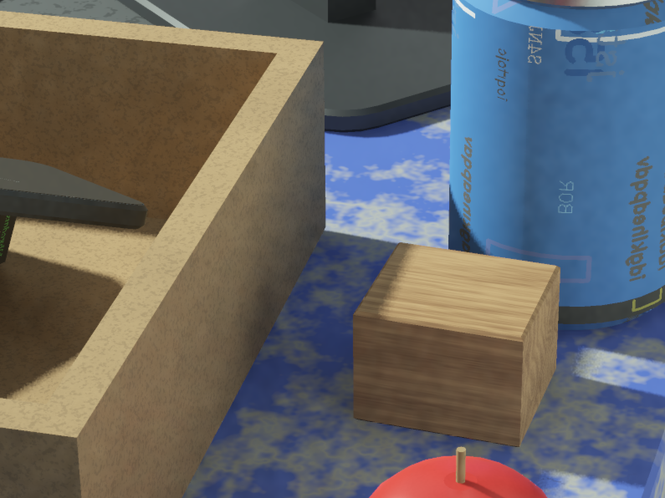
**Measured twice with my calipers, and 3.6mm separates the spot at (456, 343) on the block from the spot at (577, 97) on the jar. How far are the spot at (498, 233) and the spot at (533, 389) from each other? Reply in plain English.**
Roughly 66mm in a straight line.

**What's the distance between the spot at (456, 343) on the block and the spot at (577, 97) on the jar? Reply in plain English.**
That 3.6mm doesn't fit this picture. I'd estimate 92mm.

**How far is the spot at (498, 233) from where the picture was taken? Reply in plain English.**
Close to 788mm.

